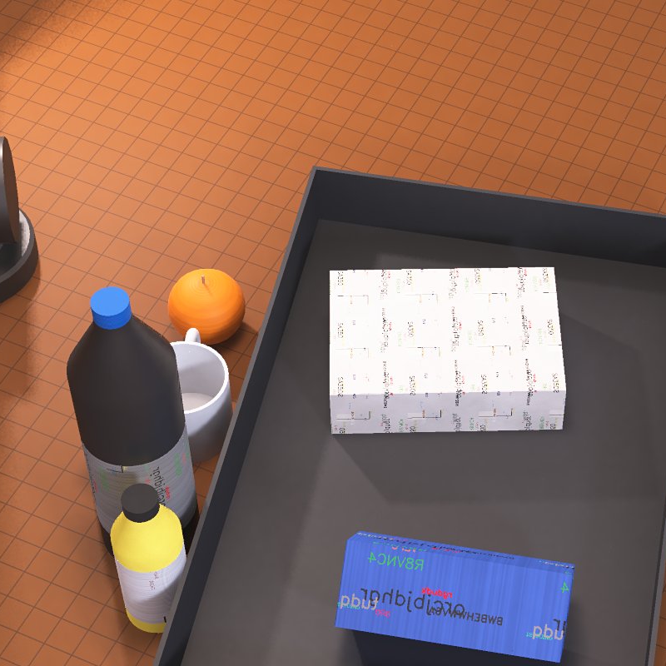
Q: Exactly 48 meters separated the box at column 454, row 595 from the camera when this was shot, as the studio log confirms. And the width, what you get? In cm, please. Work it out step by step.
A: 48 meters can't be right, so I'll go by the picture.
Depth ≈ 155.0 cm
Edge pixels: (447, 644), (462, 547)
Apparent size = √((462 - 447)² + (644 - 547)²) = 98 px
Focal length ≈ 1850 px
Physical size = depth × apparent size / focal length = 155.0 × 98 / 1850 = 8.2 cm
